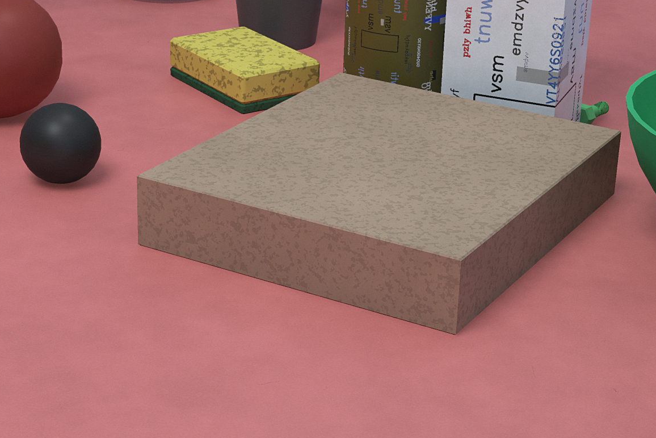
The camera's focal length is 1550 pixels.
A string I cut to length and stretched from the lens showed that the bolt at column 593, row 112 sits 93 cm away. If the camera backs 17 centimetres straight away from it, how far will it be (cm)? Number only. 110
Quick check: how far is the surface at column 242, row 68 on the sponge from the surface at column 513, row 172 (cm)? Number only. 23.7
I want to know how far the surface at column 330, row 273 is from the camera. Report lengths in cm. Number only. 70
